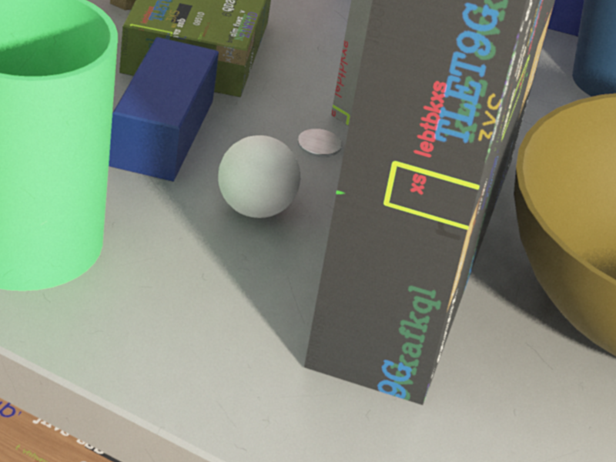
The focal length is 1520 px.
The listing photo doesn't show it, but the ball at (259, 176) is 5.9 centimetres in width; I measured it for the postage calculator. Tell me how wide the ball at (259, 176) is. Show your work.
Physical span ~ 5.9 cm (as stated)
No estimate is needed, so the answer is 5.9 cm.
